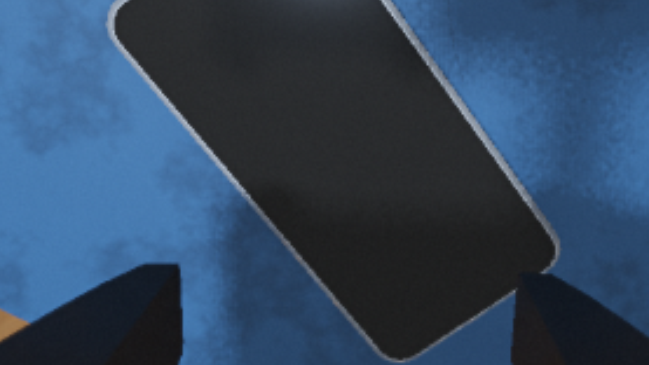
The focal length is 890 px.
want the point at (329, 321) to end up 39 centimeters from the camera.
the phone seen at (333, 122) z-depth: 26 centimeters
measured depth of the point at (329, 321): 29 centimeters
